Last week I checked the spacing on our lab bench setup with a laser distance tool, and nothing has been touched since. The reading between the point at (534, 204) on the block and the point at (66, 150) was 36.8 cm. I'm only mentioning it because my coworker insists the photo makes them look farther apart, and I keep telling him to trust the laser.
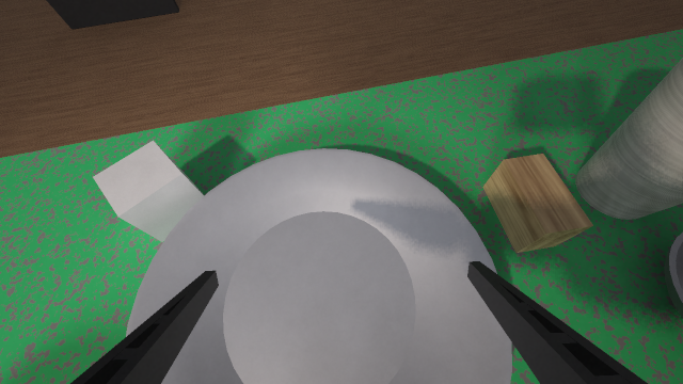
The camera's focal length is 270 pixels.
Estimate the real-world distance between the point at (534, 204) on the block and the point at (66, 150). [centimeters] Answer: 36.8 cm
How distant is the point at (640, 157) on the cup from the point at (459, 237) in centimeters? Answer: 10.5 cm
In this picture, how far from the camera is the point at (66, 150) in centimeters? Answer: 24 cm
